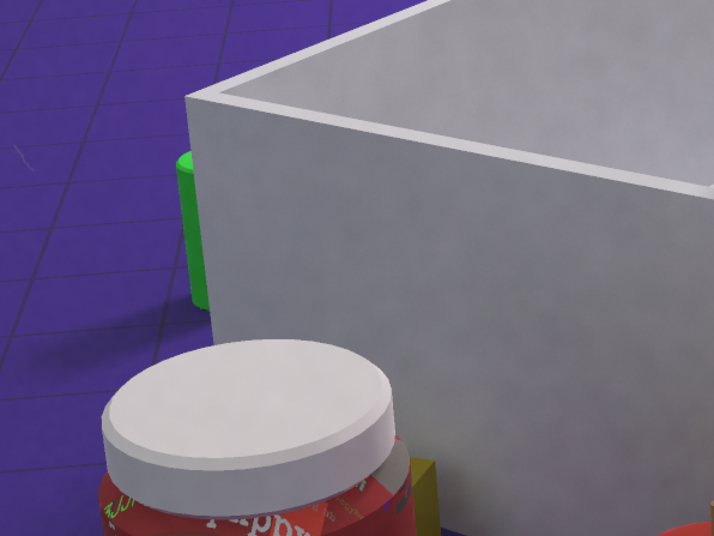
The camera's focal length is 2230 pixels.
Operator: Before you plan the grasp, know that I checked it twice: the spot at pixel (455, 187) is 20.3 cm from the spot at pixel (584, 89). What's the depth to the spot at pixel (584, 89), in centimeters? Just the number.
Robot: 75.9
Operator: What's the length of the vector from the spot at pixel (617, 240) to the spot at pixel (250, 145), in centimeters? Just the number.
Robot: 12.2
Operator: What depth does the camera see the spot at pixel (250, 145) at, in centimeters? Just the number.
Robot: 61.2
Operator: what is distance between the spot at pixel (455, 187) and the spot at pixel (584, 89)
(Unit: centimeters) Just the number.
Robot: 20.3
